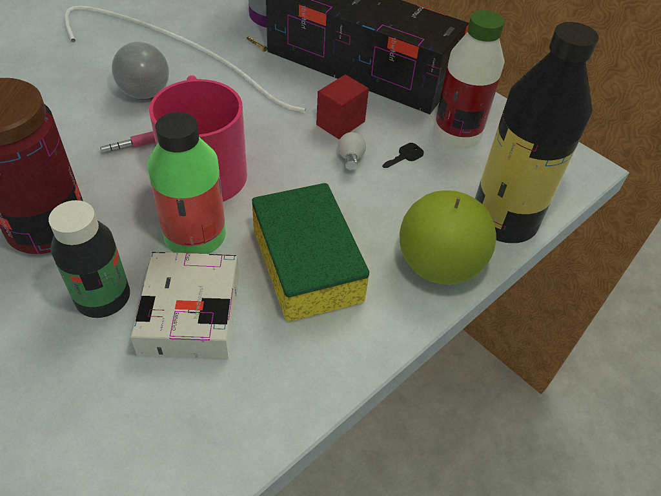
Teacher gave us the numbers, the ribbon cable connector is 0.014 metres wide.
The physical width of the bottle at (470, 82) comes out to 0.048 metres.
